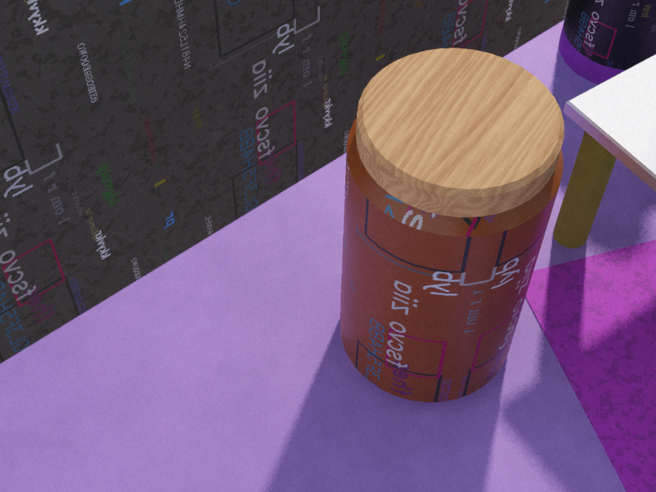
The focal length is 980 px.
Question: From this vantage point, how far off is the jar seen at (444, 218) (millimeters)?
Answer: 348 mm

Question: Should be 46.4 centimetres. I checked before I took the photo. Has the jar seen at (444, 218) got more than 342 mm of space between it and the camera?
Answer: yes

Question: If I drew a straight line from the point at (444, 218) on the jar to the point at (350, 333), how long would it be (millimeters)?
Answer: 149 mm

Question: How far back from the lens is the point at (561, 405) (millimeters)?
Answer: 604 mm

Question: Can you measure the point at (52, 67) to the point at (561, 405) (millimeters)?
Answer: 506 mm

